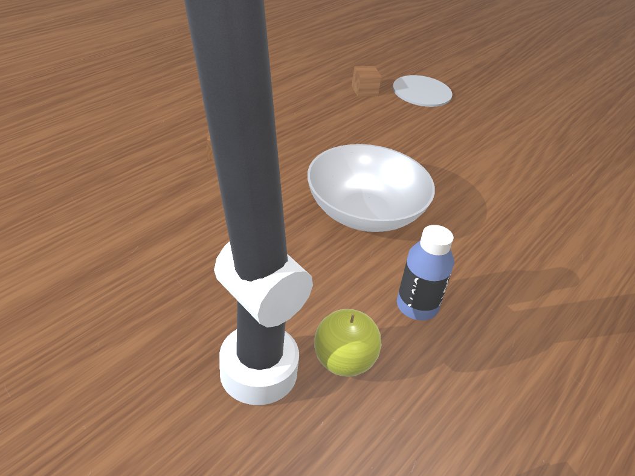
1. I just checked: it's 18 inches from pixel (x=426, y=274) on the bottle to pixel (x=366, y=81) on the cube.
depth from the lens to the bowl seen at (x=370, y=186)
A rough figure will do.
31 inches
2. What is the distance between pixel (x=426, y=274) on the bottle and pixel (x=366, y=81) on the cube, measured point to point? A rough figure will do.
18 inches
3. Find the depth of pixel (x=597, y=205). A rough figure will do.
32 inches
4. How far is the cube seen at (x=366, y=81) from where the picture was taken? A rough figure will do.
37 inches
